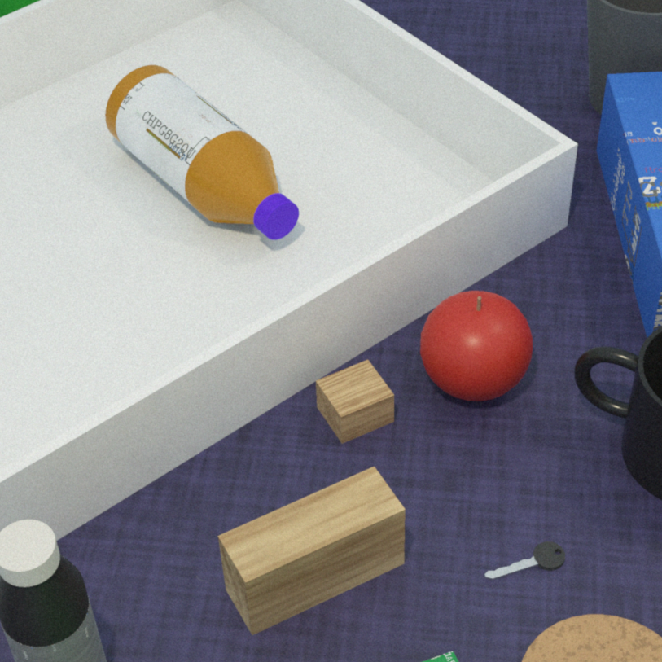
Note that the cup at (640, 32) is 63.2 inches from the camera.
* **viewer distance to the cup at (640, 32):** 63.2 inches.
